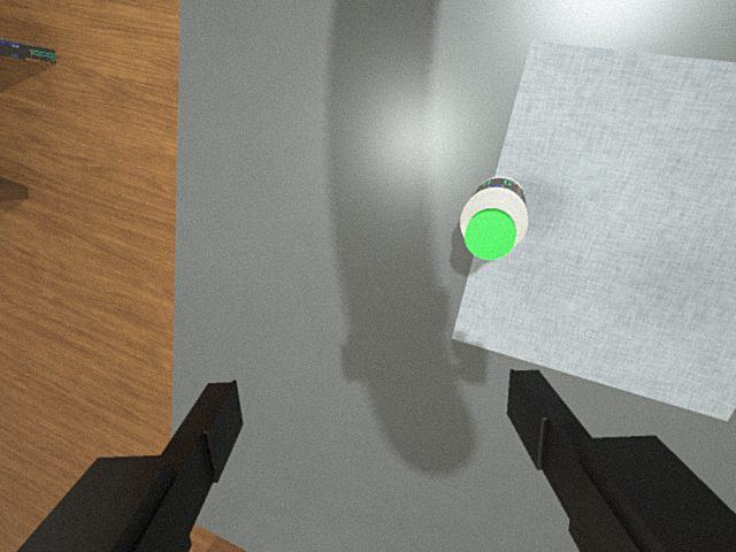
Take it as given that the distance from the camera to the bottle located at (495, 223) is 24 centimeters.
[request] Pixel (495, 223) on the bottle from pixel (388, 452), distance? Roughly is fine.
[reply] 36 centimeters
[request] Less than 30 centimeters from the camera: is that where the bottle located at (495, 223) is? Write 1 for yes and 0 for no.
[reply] 1
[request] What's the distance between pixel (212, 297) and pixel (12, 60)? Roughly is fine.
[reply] 179 centimeters
